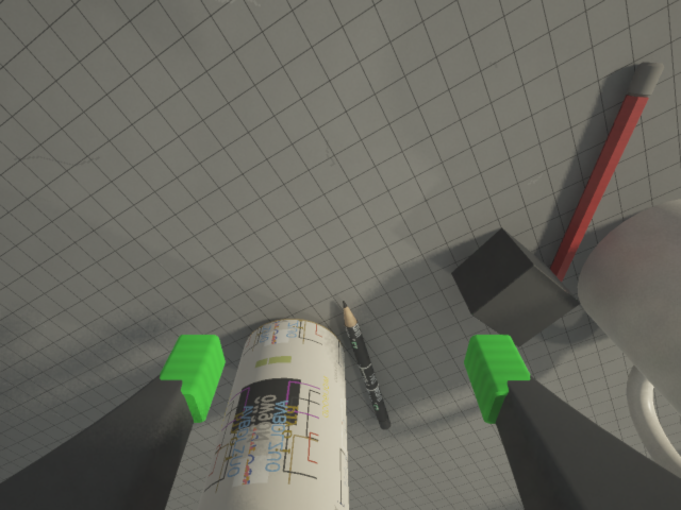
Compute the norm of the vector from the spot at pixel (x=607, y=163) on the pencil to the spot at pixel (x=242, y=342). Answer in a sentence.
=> It comes to 0.182 meters.
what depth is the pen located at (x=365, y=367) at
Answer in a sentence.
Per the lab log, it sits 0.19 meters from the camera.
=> I'll go with the given 0.19 meters.
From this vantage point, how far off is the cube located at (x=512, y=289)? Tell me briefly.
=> 0.136 meters.
